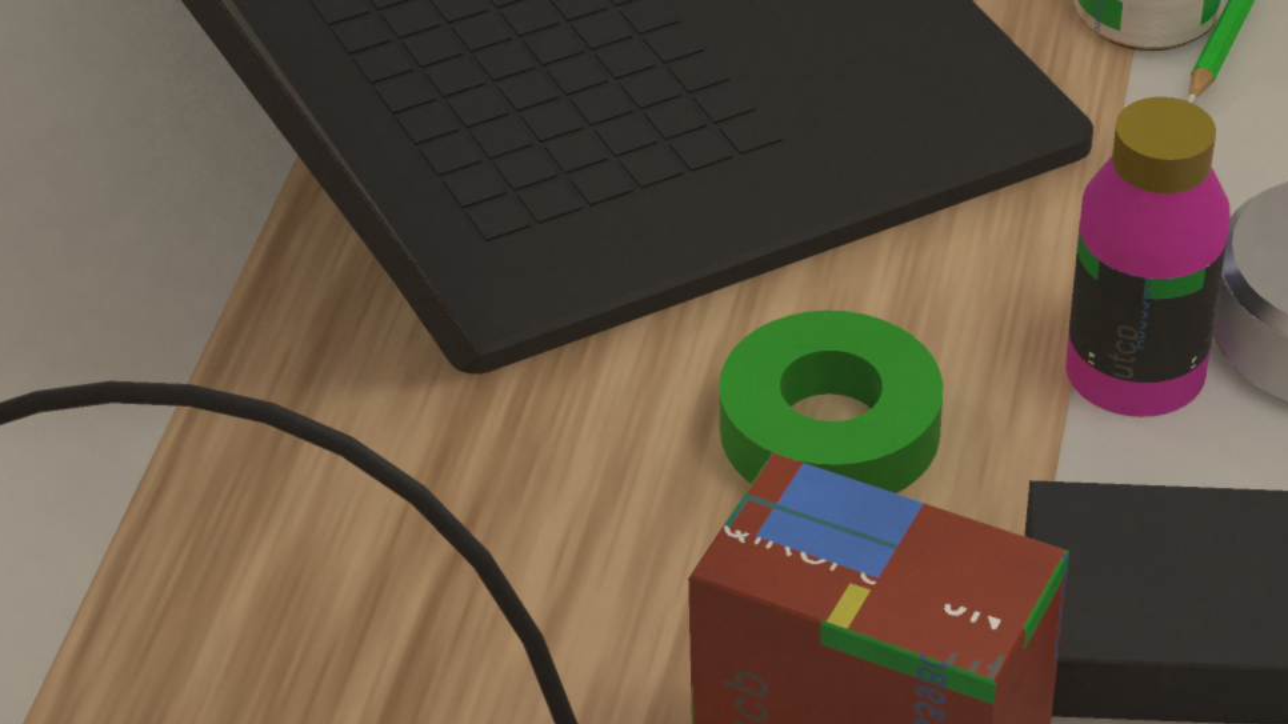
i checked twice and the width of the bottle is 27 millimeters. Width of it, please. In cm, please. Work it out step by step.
Real size = 2.7 cm (from the question)
There's nothing to calculate: the width is 2.7 cm.
